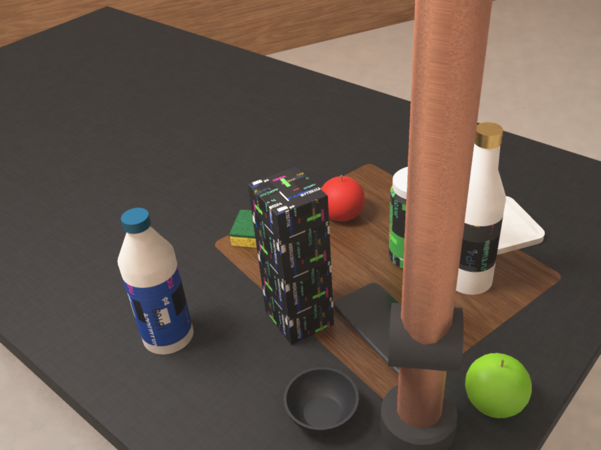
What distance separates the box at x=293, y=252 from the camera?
Approximately 28.4 inches
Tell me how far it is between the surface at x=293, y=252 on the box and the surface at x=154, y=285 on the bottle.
Approximately 6.4 inches
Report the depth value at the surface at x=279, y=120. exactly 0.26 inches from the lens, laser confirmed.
That 0.26 inches doesn't fit this picture. I'd estimate 48.9 inches.
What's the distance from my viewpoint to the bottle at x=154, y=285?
Approximately 29 inches
